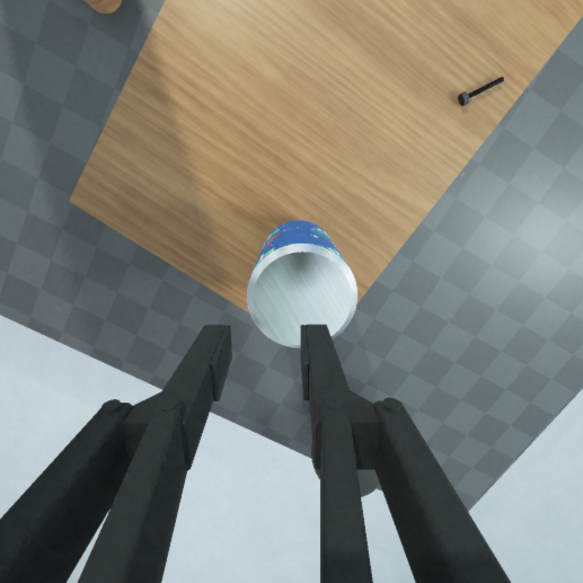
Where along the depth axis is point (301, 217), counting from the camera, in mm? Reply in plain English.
Estimated at 308 mm.
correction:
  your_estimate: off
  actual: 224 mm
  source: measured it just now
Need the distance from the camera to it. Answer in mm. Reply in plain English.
That's 224 mm.
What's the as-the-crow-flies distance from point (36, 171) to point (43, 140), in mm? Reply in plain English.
It comes to 20 mm.
